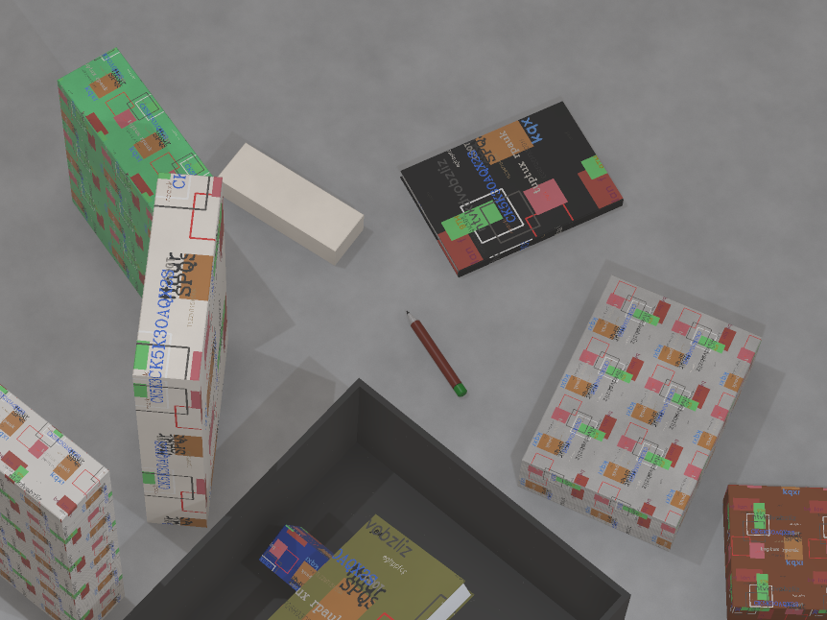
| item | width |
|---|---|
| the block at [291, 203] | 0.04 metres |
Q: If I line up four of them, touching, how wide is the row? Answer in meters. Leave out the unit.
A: 0.16
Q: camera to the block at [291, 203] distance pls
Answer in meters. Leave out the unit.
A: 2.11
